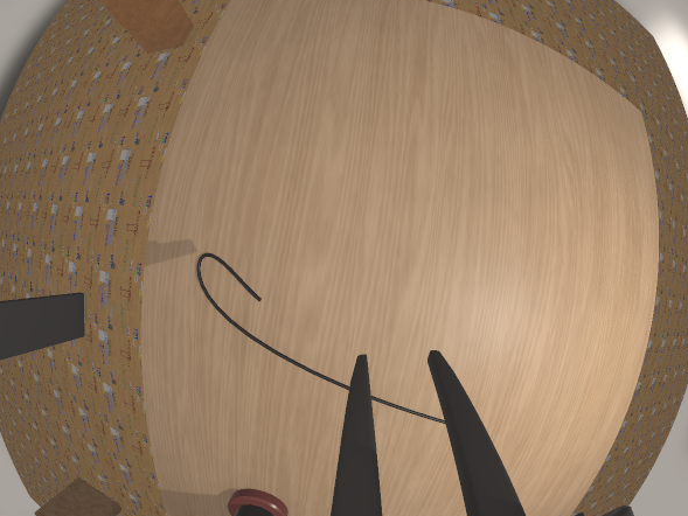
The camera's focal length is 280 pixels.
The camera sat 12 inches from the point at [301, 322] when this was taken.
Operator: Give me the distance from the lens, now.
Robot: The range from the camera to the point at [301, 322] is 12 inches.
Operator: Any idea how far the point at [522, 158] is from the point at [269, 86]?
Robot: From the point at [522, 158] to the point at [269, 86] it is 13.8 inches.
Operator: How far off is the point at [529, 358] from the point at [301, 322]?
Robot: The vector from the point at [301, 322] to the point at [529, 358] has a length of 12.2 inches.
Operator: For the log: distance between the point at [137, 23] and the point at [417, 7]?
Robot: Measured in 3D, the distance from the point at [137, 23] to the point at [417, 7] is 72.7 inches.
